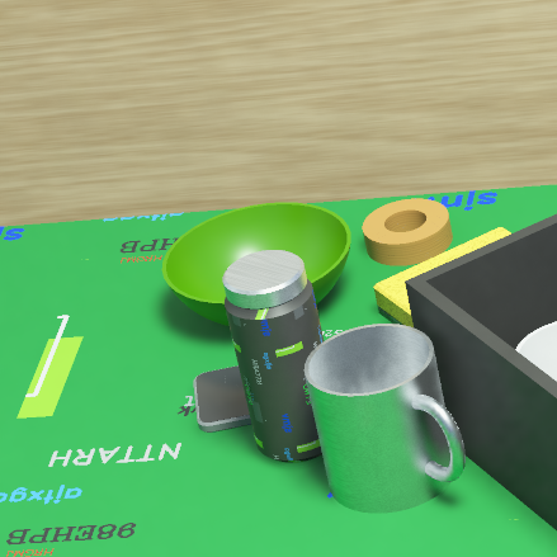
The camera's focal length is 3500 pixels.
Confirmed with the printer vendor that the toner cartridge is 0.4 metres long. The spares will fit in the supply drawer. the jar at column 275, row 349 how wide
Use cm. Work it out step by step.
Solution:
Distance from the camera ≈ 234.4 cm
Edges: (239, 365), (313, 349)
Apparent size = sqrt((313 - 239)^2 + (365 - 349)^2) = 76 px
Actual size = distance from the camera * apparent size / focal length = 234.4 * 76 / 3500 = 5.1 cm
